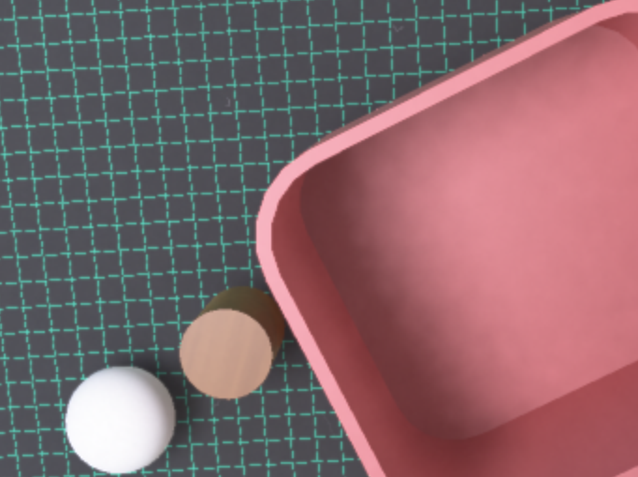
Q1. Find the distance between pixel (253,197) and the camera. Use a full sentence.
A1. Along the camera's viewing axis, pixel (253,197) is 350 millimeters out.

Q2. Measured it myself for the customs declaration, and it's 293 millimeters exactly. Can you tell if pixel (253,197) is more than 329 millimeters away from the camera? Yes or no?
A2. no

